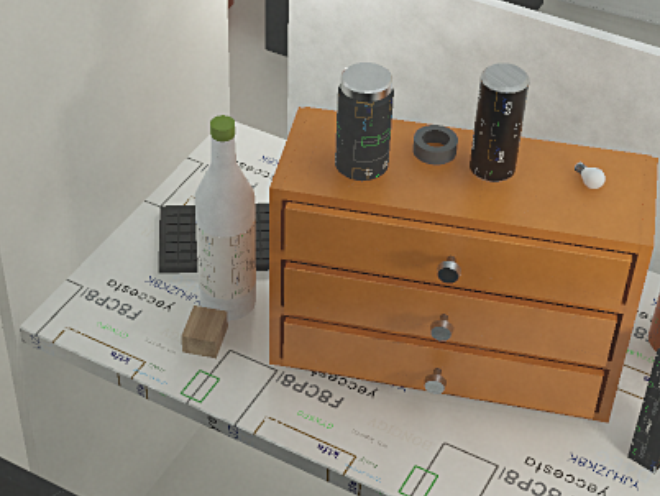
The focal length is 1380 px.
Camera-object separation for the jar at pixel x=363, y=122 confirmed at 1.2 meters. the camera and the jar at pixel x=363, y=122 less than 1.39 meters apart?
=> yes
